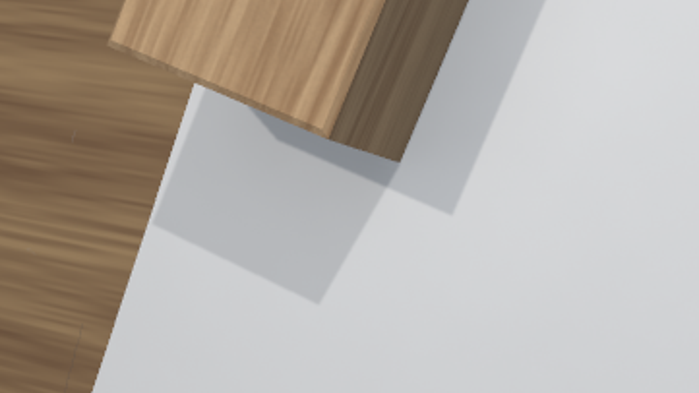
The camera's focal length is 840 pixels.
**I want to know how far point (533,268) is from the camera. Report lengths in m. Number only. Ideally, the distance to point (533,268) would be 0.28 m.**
0.219

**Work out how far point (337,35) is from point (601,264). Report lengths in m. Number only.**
0.098

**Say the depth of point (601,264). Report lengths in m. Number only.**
0.215

